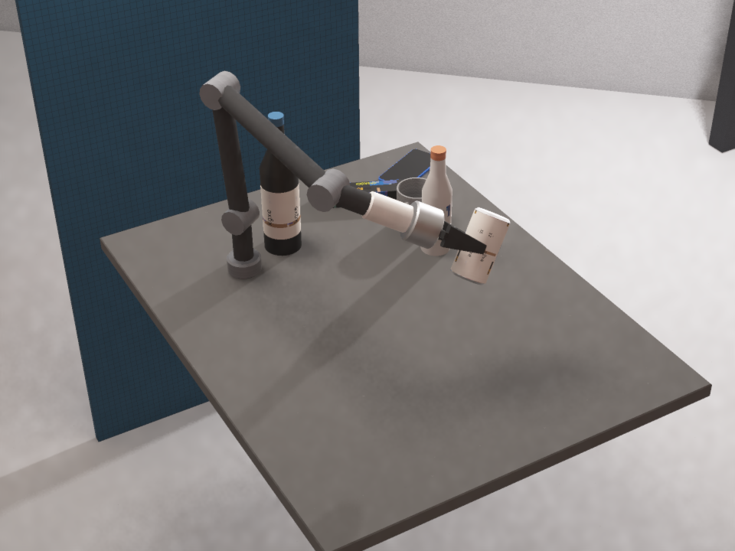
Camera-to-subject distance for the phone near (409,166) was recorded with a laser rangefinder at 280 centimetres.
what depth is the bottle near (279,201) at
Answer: It's 246 centimetres away.
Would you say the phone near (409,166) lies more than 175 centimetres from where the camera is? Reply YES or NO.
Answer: YES
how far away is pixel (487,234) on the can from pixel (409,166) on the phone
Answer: Straight line: 69 centimetres.
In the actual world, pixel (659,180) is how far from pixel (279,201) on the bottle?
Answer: 219 centimetres
